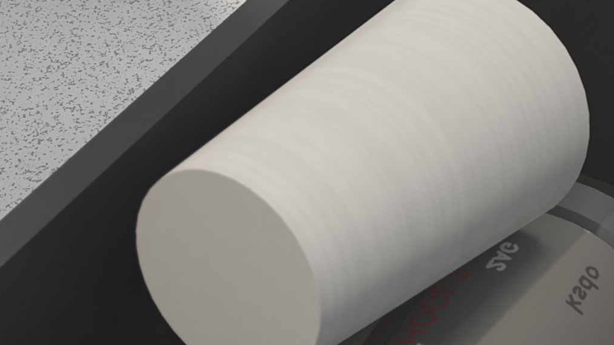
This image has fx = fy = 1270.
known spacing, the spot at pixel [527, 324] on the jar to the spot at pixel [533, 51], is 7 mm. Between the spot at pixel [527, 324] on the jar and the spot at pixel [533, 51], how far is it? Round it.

Roughly 7cm. The 7 mm figure must have the wrong number or unit.

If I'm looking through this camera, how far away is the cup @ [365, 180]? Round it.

25cm.

